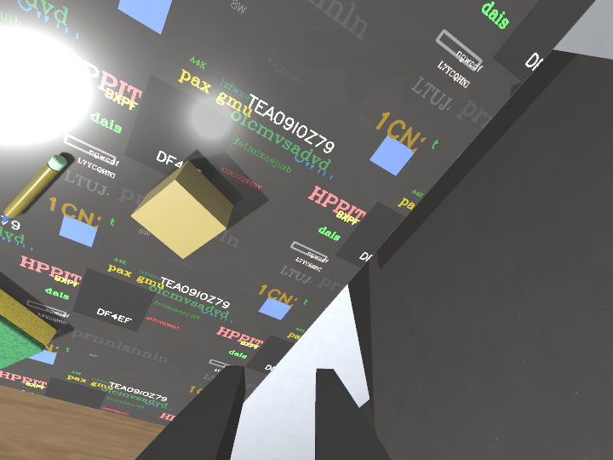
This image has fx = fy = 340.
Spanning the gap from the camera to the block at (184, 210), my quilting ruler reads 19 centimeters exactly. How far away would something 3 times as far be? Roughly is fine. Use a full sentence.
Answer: It works out to 57 centimeters.
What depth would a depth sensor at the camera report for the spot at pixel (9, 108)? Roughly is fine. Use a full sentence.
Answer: In camera coordinates, the spot at pixel (9, 108) has a depth of 18 centimeters.
